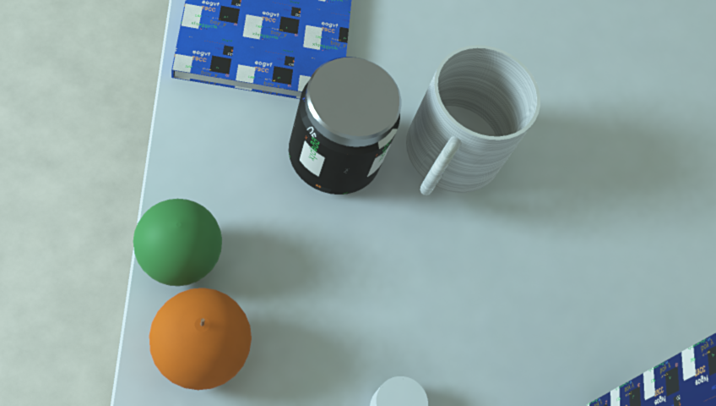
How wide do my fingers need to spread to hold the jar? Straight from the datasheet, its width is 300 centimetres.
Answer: Roughly 8 centimetres. The 300 centimetres figure must have the wrong number or unit.
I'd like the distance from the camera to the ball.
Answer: That's 66 centimetres.
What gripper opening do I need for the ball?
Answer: I'd put it at 6 centimetres.
